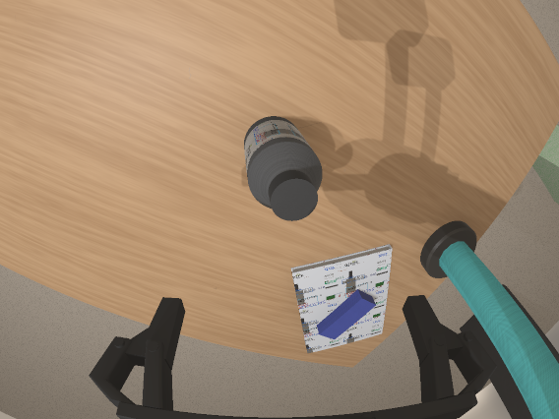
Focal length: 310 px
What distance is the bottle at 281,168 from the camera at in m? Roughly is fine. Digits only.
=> 0.19
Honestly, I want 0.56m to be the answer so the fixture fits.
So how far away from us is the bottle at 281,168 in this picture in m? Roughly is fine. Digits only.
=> 0.19
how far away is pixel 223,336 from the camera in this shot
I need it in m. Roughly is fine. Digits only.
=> 0.42
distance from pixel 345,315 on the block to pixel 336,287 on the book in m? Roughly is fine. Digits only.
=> 0.04
